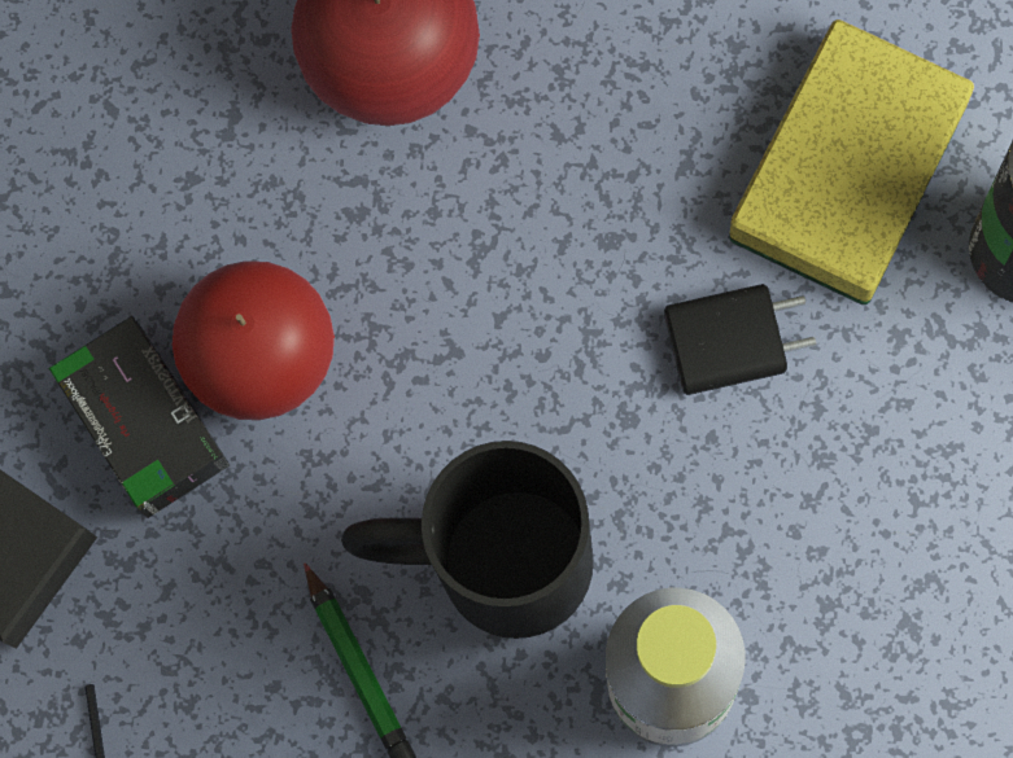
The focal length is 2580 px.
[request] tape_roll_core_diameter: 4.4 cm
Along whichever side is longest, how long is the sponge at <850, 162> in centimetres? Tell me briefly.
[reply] About 11.1 cm.
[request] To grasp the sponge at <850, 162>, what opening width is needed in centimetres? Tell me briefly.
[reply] roughly 6.9 cm
